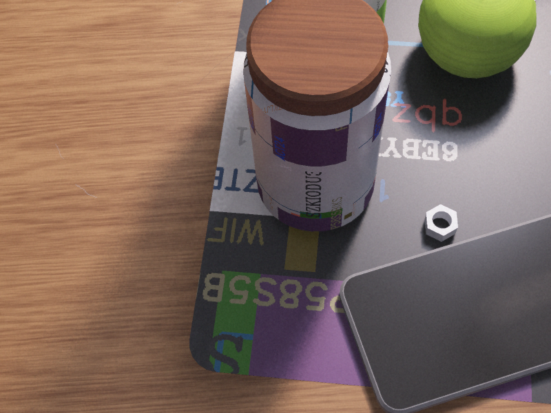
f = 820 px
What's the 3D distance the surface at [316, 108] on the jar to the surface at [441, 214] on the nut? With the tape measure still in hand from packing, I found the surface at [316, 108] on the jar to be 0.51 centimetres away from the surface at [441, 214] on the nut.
Roughly 13.7 centimetres. The 0.51 centimetres figure must have the wrong number or unit.
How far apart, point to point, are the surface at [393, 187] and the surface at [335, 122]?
About 12 centimetres
